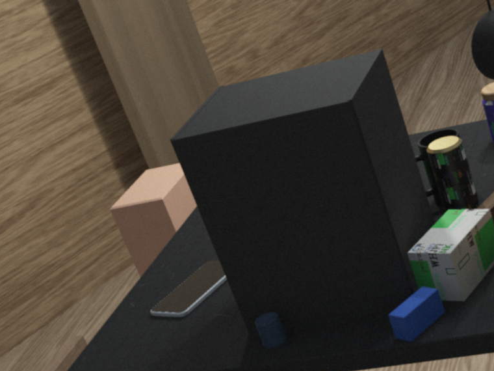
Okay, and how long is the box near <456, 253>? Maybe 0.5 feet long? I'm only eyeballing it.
Estimated 0.4 feet.
